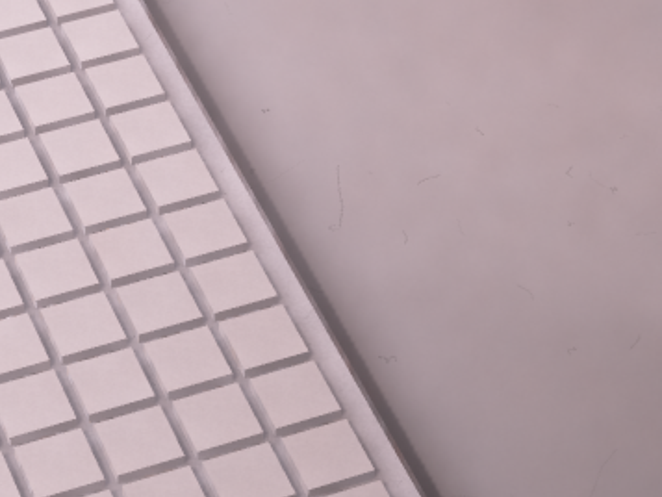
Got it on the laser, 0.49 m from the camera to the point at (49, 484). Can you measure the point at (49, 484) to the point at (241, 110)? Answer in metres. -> 0.128 m
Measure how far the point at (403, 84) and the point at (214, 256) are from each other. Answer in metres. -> 0.082 m
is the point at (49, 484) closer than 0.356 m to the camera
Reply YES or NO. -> NO
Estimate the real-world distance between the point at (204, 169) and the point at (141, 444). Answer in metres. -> 0.078 m
